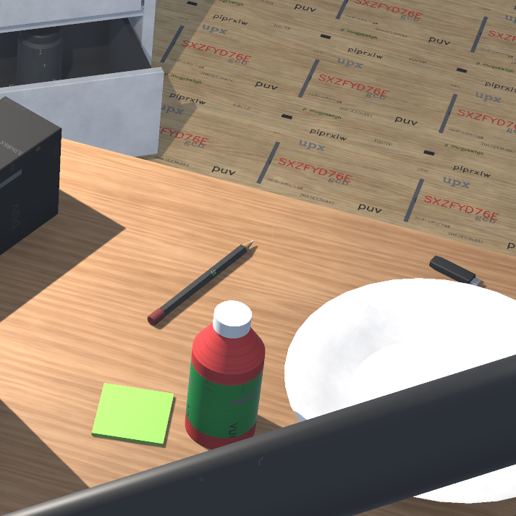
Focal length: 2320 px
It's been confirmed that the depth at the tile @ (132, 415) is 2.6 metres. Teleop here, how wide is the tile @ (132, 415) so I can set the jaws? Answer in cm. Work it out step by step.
Depth ≈ 260.0 cm (from the question)
Endpoints: (97, 409), (167, 419)
Span in the image = √((167 − 97)² + (419 − 409)²) = 71 px
Actual span = depth × span in the image ÷ focal length = 260.0 × 71 ÷ 2320 = 8.0 cm
